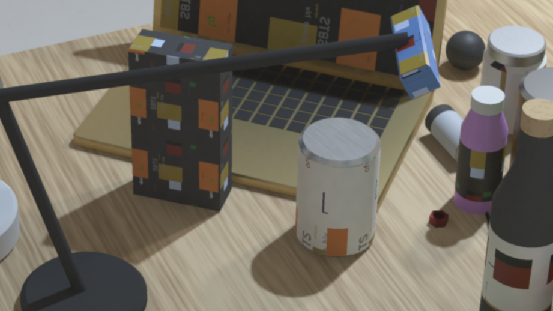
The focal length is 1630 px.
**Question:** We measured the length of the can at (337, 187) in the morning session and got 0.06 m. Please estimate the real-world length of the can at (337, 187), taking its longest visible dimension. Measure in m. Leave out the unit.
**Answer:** 0.06

